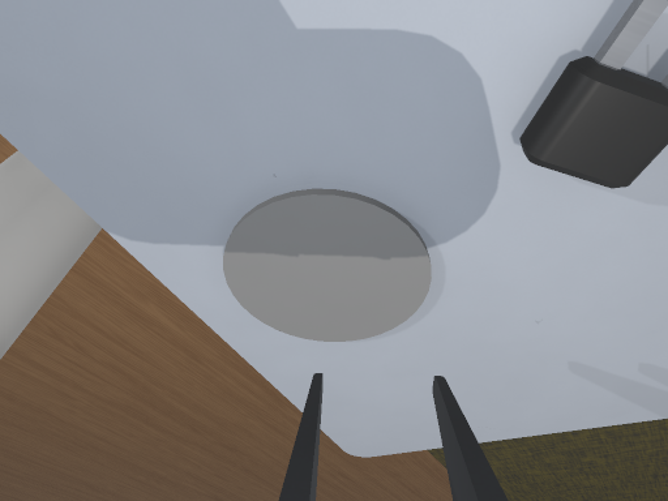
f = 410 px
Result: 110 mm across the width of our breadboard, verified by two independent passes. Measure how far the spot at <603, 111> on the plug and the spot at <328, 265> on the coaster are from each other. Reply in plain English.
It's about 109 mm.
